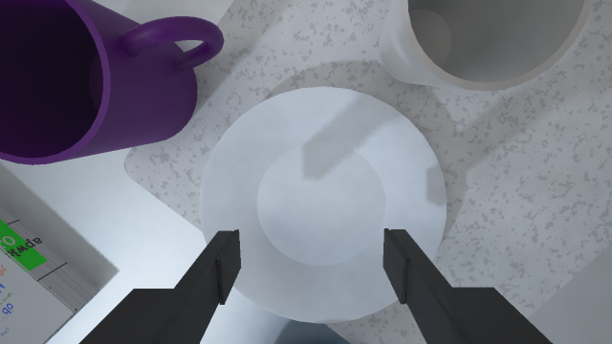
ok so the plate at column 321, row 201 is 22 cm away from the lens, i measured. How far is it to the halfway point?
11 cm
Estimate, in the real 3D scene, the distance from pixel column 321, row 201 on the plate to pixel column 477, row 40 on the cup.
roughly 13.4 cm
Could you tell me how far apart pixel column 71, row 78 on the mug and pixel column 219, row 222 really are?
roughly 12.9 cm
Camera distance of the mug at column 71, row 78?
roughly 19.5 cm
